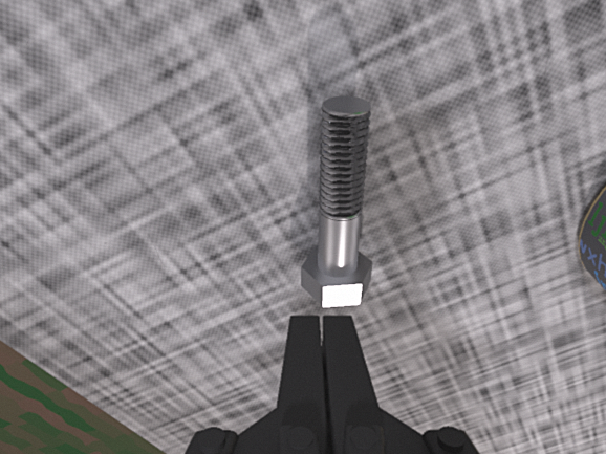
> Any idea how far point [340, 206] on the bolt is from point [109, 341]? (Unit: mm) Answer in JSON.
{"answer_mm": 130}
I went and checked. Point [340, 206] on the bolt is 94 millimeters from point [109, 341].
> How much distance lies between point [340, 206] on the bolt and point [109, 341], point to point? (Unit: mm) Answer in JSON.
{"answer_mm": 94}
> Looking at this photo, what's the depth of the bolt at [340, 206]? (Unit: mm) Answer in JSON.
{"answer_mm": 114}
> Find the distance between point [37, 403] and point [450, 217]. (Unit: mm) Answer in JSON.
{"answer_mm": 1014}
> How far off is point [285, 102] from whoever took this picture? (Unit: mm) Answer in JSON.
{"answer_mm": 112}
